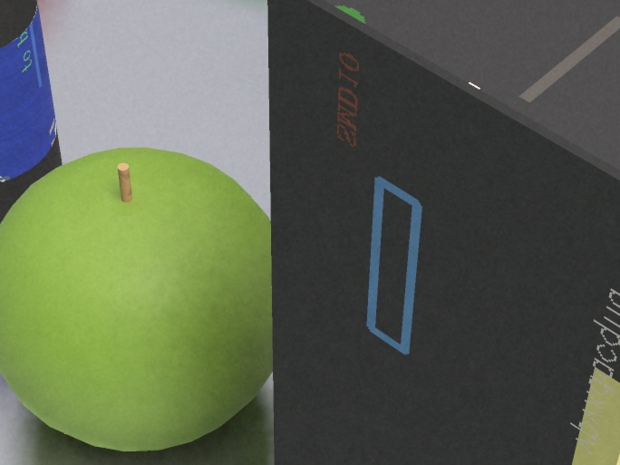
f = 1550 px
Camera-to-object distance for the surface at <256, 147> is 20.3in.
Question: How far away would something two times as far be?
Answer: 40.6in

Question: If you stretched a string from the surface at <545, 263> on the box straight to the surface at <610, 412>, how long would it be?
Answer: 1.1in

